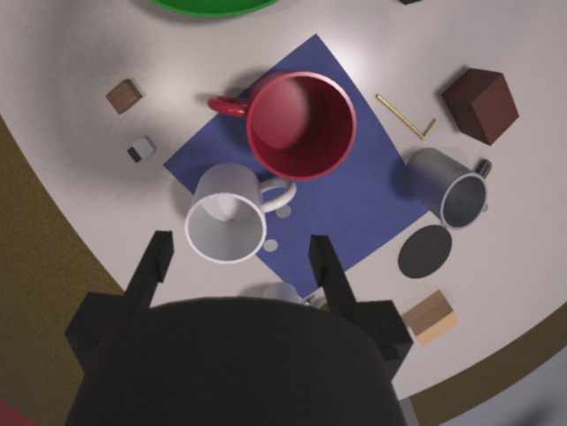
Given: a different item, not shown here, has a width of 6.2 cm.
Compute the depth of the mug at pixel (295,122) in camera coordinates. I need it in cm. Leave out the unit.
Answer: 31.7
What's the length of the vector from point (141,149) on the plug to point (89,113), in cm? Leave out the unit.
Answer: 7.8
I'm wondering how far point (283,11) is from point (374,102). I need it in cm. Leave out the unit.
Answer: 13.7
